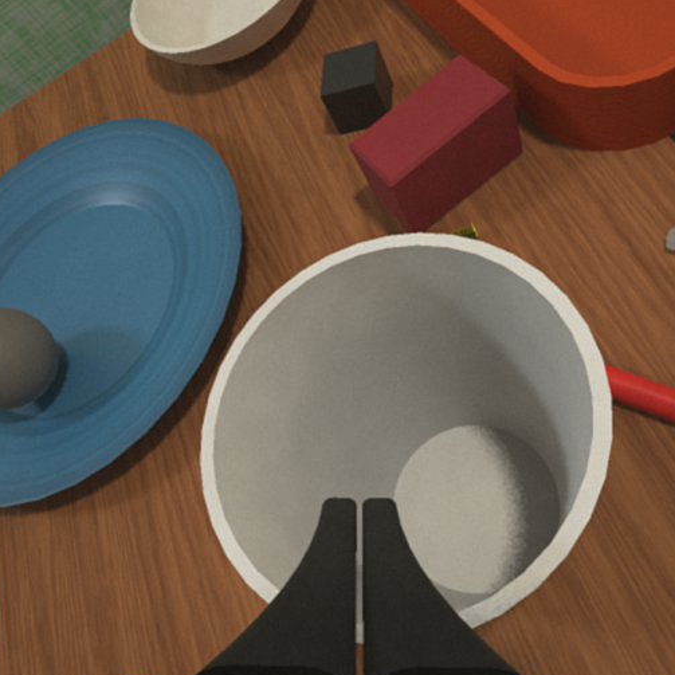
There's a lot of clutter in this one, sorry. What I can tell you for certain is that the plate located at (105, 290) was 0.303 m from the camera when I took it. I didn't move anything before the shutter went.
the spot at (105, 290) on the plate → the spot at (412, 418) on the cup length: 0.171 m
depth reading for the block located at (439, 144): 0.227 m
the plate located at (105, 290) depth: 0.303 m
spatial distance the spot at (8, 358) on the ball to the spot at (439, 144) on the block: 0.182 m
